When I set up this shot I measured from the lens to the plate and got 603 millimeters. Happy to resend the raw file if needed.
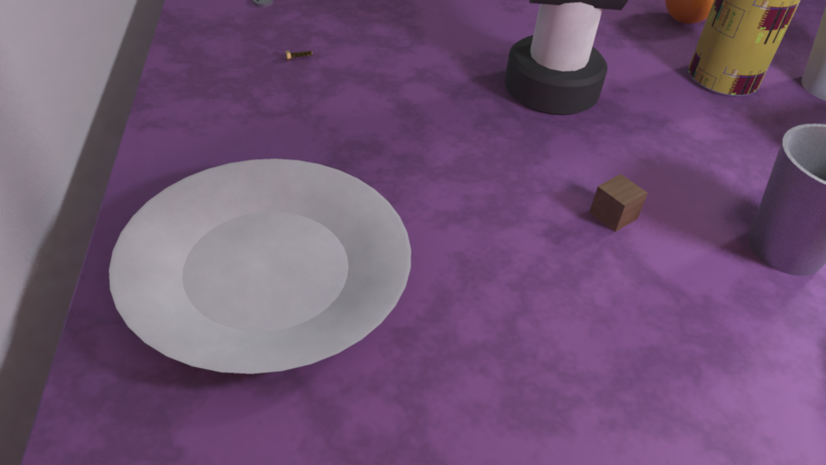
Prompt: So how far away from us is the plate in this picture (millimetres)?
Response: The z-distance from the camera to the plate is 603 millimeters.

